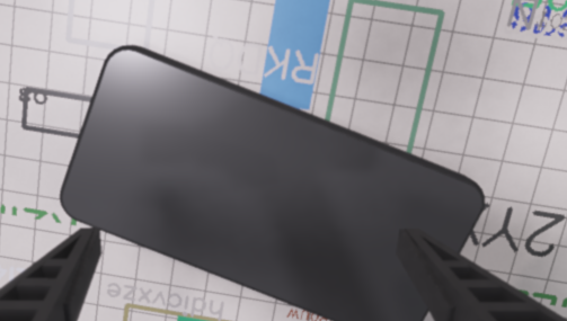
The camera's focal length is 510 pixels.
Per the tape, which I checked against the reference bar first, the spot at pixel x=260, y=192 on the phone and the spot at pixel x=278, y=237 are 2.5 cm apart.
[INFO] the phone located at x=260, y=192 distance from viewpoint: 25.2 cm
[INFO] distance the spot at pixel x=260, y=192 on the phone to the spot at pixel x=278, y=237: 2.5 cm
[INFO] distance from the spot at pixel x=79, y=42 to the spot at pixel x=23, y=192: 8.5 cm
